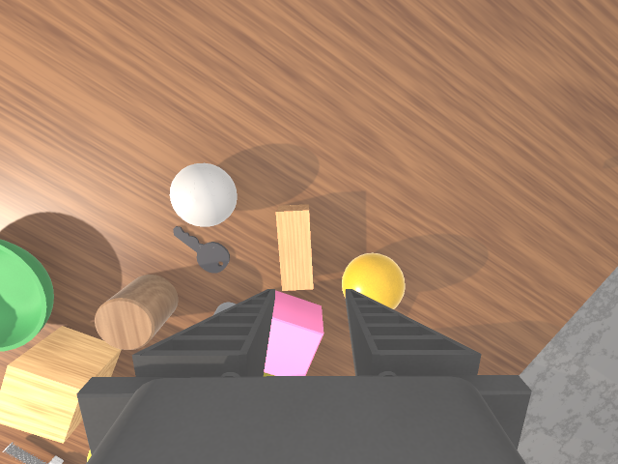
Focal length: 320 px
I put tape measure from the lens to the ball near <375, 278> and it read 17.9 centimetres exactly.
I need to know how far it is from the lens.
17.9 centimetres
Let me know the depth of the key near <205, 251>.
~20.9 centimetres
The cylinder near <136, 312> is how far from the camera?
~18.3 centimetres
